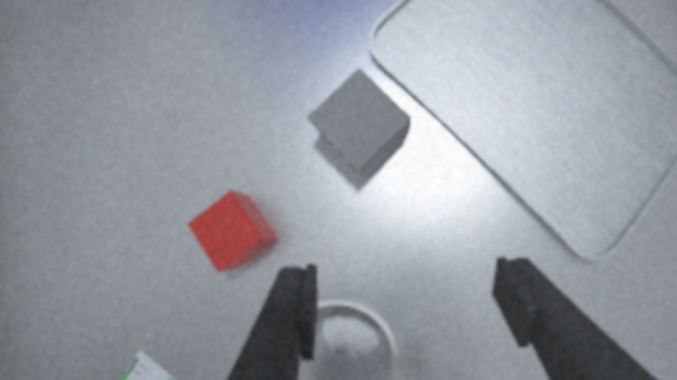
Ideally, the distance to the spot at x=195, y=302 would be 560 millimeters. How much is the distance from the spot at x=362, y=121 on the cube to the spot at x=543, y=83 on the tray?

171 millimeters.

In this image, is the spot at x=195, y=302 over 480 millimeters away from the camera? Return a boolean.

False

